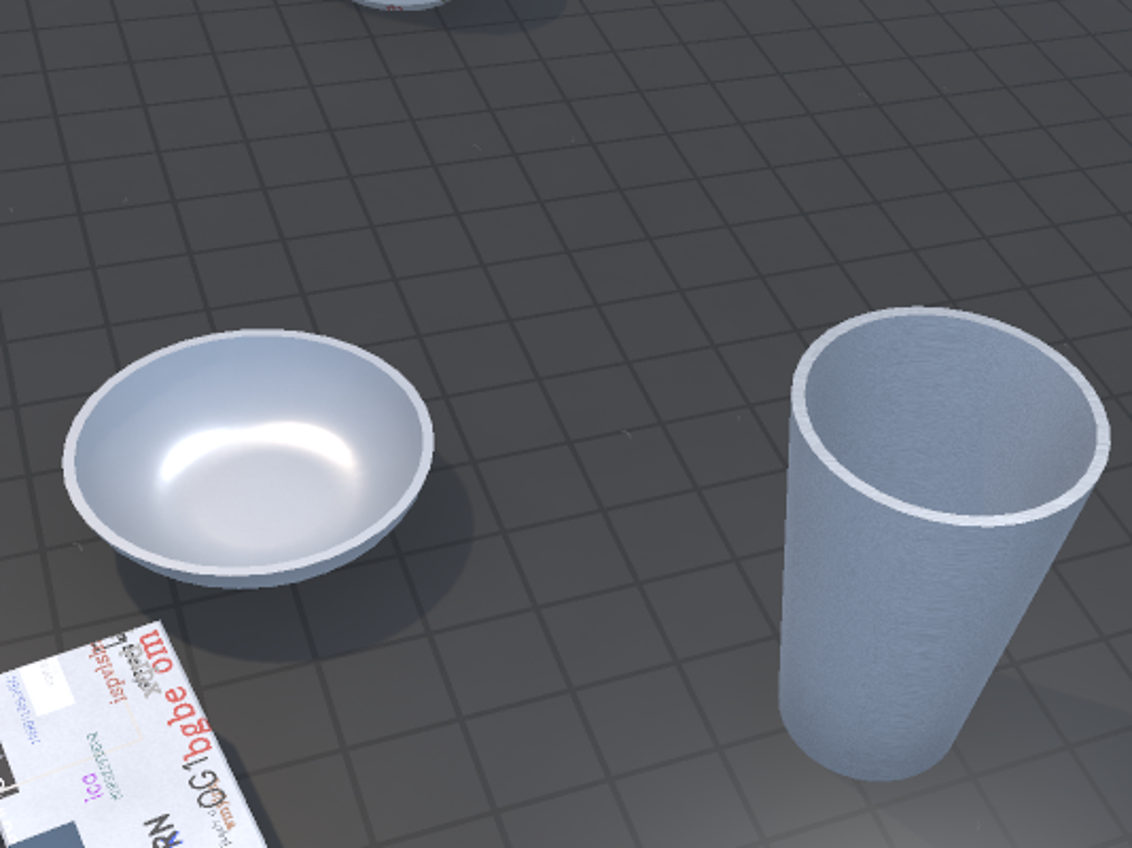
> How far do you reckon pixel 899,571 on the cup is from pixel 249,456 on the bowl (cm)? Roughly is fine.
Around 22 cm
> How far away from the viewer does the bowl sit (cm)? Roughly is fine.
Around 46 cm
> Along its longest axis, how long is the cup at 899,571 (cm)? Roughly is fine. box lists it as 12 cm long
12 cm
